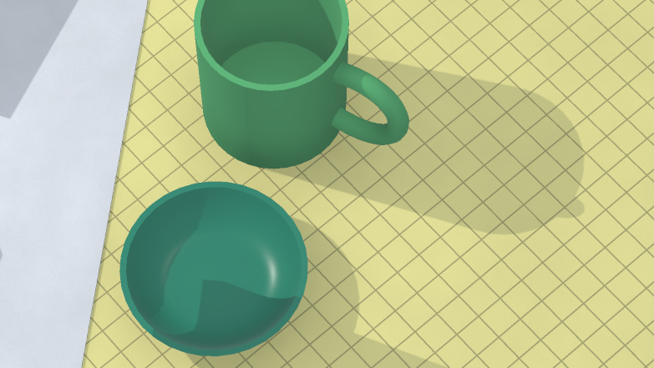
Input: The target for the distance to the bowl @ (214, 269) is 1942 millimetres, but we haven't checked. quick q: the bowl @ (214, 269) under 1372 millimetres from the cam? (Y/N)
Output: Y
